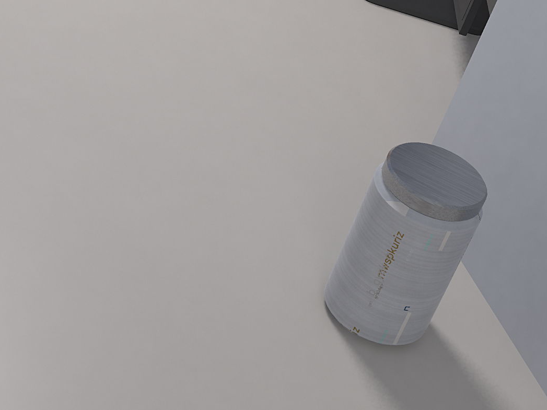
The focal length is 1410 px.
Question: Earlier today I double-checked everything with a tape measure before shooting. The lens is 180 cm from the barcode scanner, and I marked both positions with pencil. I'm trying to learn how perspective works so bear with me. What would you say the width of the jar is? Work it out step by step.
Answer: Distance from the camera ≈ 108.8 cm
Endpoints: (354, 219), (455, 269)
Size in pixels = sqrt((455 - 354)^2 + (269 - 219)^2) = 113 px
Actual size = distance from the camera * size in pixels / focal length = 108.8 * 113 / 1410 = 8.7 cm
